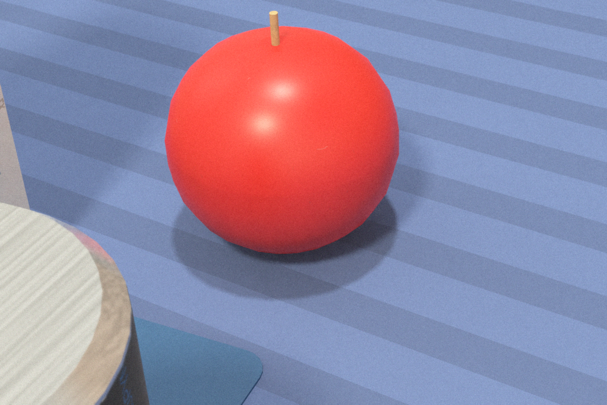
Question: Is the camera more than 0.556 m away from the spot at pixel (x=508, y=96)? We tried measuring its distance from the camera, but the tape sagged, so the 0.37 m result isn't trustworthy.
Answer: No.

